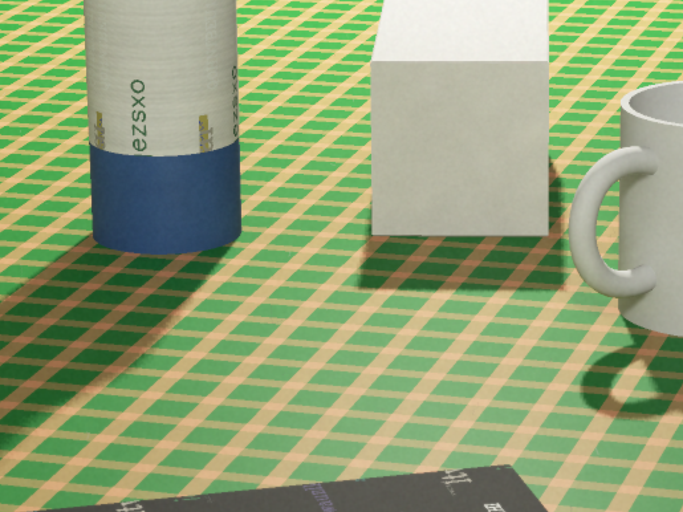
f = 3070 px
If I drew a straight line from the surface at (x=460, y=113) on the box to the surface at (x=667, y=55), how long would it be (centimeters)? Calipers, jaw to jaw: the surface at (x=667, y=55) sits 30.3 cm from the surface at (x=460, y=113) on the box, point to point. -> 30.3 cm
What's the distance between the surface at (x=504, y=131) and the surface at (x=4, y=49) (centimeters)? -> 37.7 cm
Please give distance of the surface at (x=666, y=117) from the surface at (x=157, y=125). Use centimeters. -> 18 cm
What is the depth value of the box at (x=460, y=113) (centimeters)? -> 109.7 cm
